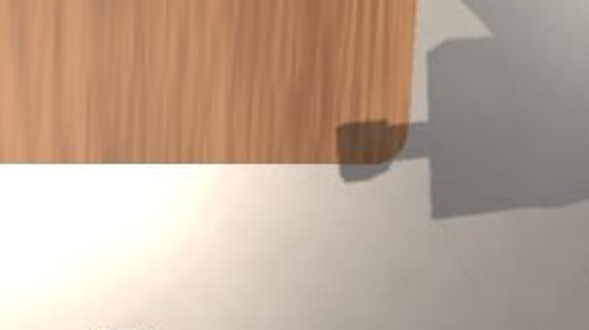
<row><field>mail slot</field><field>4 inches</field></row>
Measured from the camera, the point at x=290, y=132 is 8.5 inches away.
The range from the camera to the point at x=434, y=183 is 8.9 inches.
